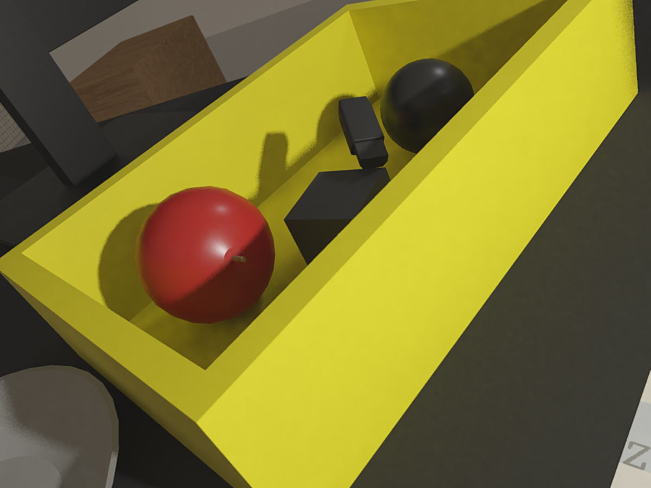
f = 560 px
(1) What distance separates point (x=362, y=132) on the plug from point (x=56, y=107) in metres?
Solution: around 0.362 m
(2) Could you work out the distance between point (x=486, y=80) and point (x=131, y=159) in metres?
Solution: around 0.34 m
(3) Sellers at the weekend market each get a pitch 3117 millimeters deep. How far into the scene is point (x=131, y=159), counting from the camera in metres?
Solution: around 0.539 m
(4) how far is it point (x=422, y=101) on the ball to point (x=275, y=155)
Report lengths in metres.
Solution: around 0.117 m
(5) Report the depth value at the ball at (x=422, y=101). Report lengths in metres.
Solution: around 0.313 m
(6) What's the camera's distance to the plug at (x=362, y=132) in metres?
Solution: around 0.285 m
